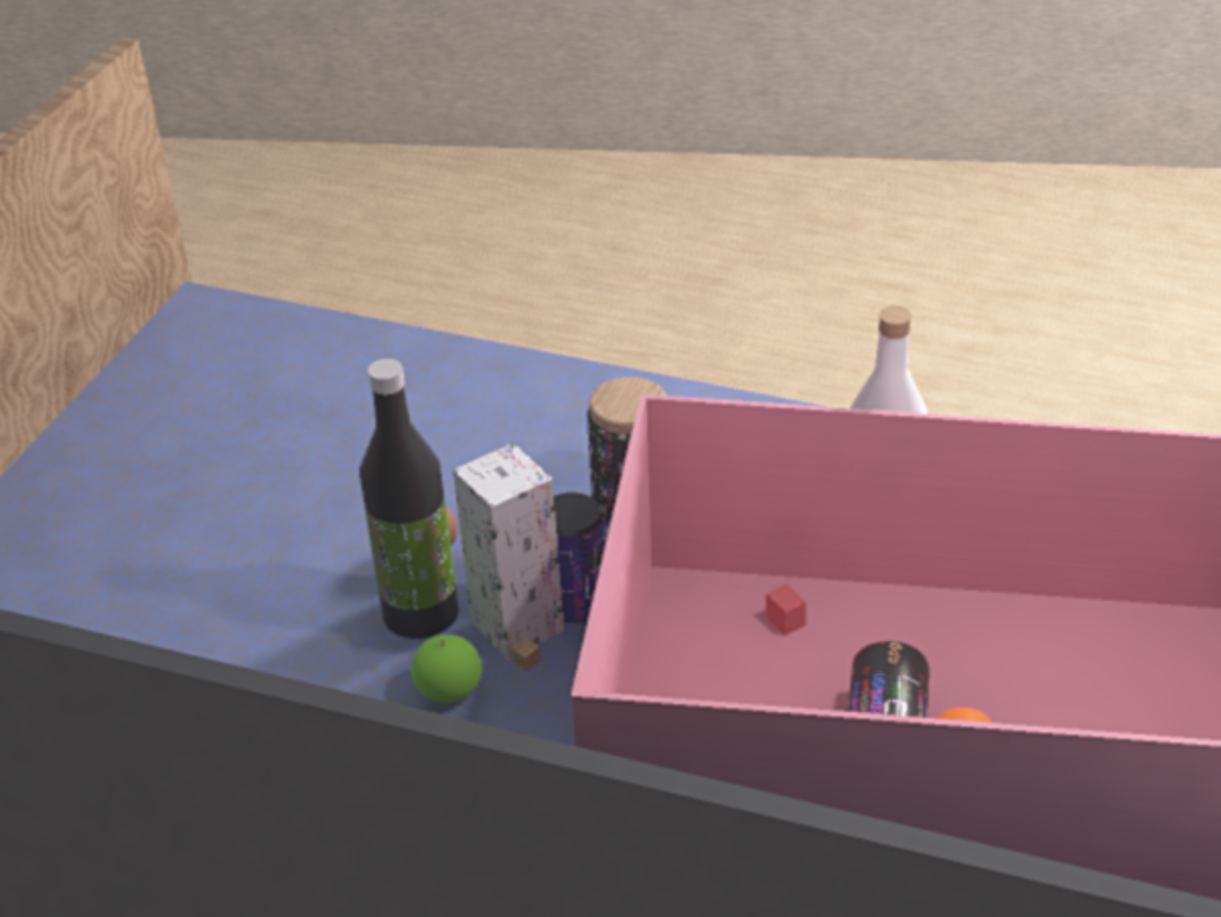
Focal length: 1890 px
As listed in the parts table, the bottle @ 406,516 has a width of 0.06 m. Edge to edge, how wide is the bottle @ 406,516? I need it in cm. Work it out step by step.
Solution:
Real size ≈ 6.0 cm (from the question)
Answer: 6.0 cm
